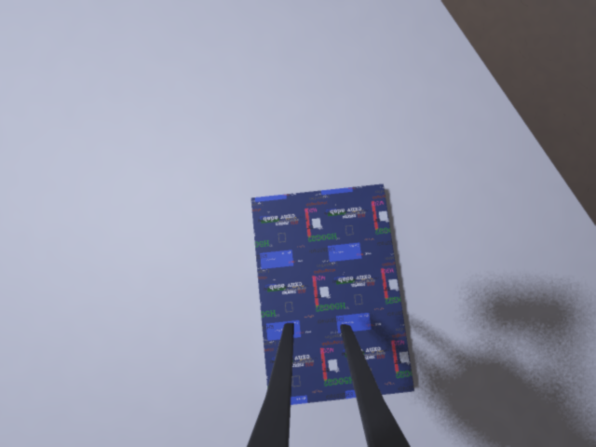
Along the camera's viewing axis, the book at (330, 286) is 24.7 centimeters out.
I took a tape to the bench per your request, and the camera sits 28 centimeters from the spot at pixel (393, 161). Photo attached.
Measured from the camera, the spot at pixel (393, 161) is 28 centimeters away.
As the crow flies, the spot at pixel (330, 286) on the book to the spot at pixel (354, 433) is 14.3 centimeters.
